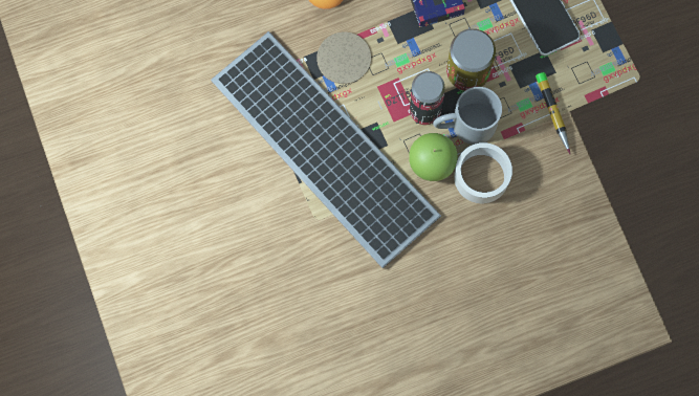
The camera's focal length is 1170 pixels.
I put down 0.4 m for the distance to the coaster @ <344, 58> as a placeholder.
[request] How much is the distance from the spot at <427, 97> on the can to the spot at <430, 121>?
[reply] approx 0.1 m
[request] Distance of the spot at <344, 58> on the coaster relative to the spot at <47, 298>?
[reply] approx 1.1 m
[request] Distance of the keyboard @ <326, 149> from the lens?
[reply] Depth: 2 m.
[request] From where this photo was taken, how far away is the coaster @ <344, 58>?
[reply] 2 m or so.
